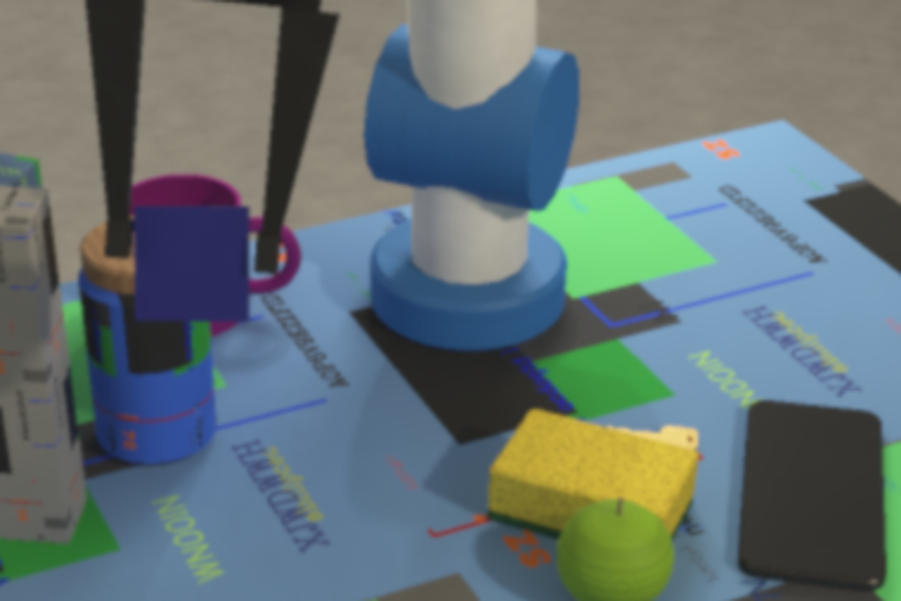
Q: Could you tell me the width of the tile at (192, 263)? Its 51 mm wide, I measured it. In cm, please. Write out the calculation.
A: Actual span = 5.1 cm, as given
No estimate is needed, so the answer is 5.1 cm.
